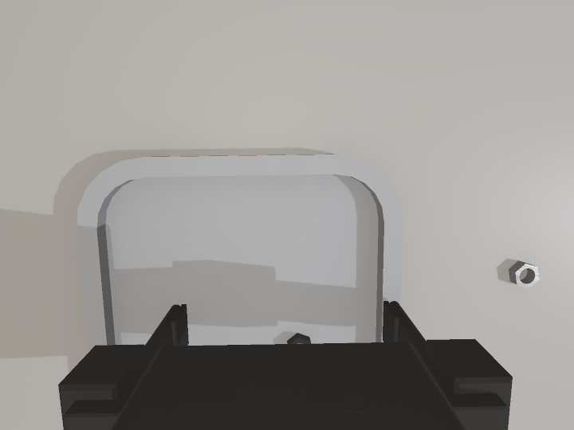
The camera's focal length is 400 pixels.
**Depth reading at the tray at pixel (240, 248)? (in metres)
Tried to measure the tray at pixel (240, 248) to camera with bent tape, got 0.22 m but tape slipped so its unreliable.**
0.161

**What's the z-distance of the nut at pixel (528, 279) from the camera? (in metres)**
0.171

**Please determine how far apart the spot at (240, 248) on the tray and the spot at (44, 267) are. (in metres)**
0.079

